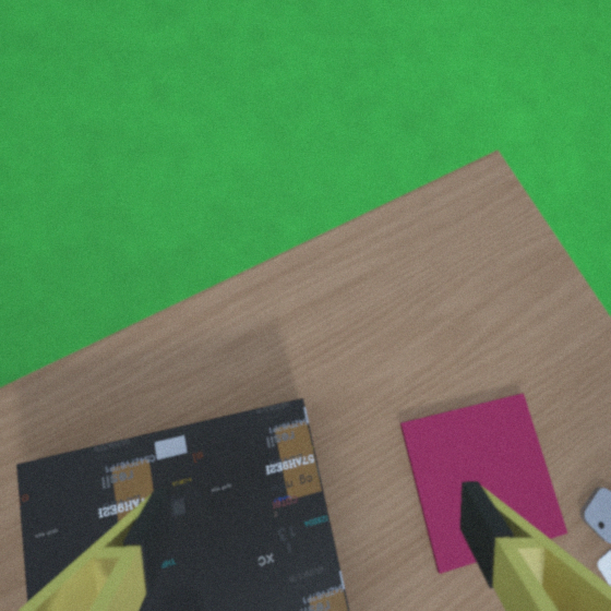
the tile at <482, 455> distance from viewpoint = 24.2 centimeters
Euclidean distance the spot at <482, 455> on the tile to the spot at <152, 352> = 19.6 centimeters
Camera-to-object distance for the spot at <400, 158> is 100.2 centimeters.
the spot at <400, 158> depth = 100.2 centimeters
